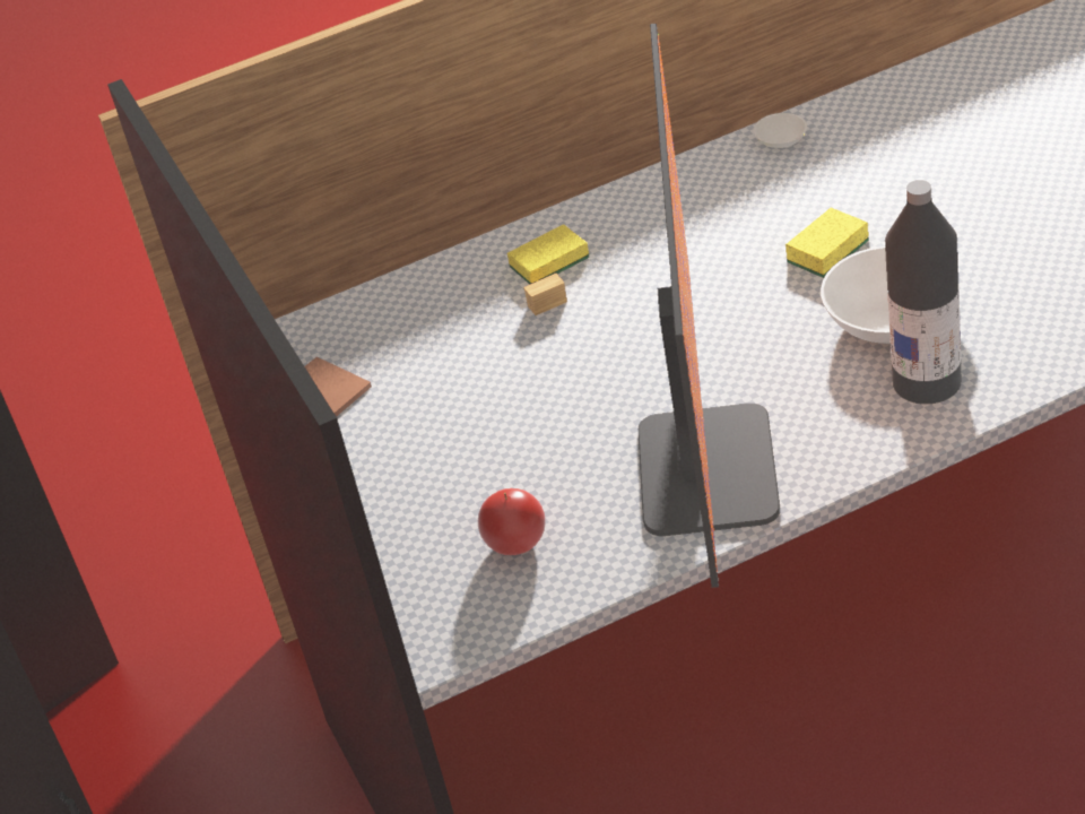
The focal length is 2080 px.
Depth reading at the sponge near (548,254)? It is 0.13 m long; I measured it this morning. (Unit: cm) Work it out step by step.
Actual size: about 13.0 cm (from the question)
Edge pixels: (516, 271), (580, 238)
Size in pixels = sqrt((580 - 516)^2 + (271 - 238)^2) = 72 px
Depth = focal length * actual size / size in pixels = 2080 * 13.0 / 72 = 375.6 cm
